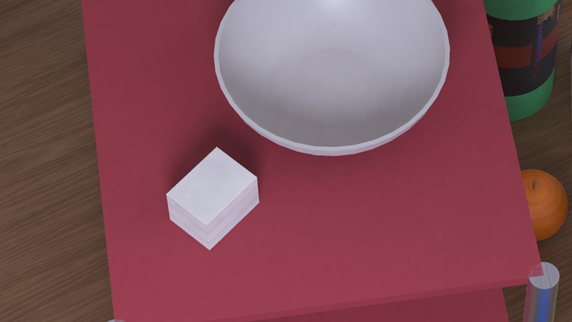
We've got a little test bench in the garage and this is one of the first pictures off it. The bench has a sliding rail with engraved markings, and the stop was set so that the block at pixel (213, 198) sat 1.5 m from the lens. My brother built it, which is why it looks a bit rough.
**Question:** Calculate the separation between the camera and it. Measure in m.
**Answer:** The depth of the block at pixel (213, 198) is 1.5 m.

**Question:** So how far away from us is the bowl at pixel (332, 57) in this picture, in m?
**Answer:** The z-distance from the camera to the bowl at pixel (332, 57) is 1.59 m.

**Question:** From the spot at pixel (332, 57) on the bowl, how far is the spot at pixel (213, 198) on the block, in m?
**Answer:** The direct distance between the spot at pixel (332, 57) on the bowl and the spot at pixel (213, 198) on the block works out to 0.16 m.

